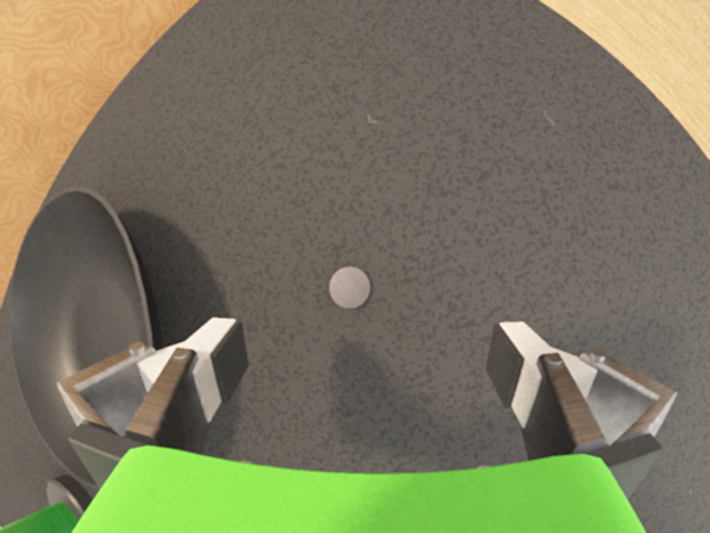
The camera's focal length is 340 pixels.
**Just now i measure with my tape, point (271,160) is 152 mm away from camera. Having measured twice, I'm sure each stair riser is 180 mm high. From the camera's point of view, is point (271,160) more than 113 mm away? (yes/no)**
yes

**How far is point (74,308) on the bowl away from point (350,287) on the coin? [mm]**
approx. 191 mm

